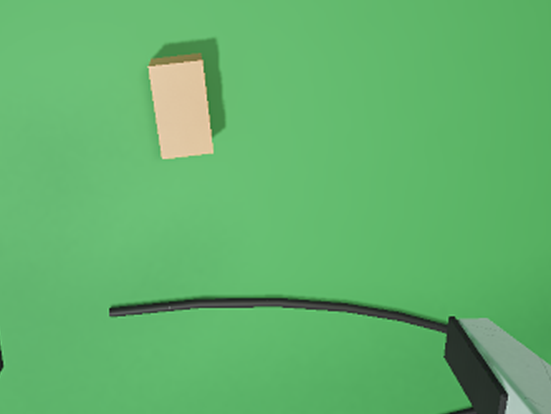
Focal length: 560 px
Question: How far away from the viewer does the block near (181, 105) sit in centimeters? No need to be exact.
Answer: 28 centimeters.

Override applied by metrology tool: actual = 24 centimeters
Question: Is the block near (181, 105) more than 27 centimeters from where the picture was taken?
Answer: No.

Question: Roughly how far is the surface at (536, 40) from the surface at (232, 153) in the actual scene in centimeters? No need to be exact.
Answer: 16 centimeters.

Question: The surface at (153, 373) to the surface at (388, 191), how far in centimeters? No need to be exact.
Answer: 16 centimeters.

